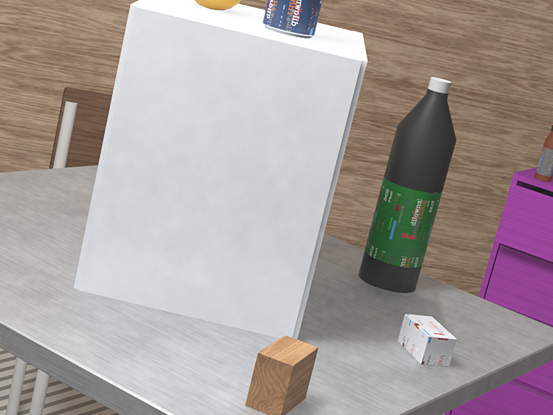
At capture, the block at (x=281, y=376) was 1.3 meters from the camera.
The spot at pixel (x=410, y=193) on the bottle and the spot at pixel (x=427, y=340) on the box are 0.31 meters apart.
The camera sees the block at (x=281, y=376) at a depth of 1.3 meters.
